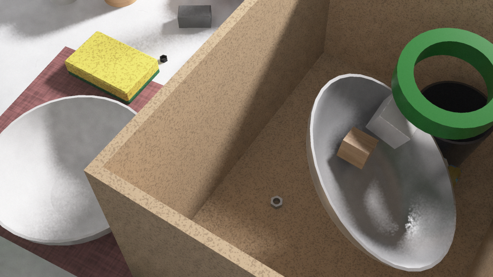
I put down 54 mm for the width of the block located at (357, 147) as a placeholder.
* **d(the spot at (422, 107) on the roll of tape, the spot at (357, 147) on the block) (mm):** 68
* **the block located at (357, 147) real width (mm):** 29
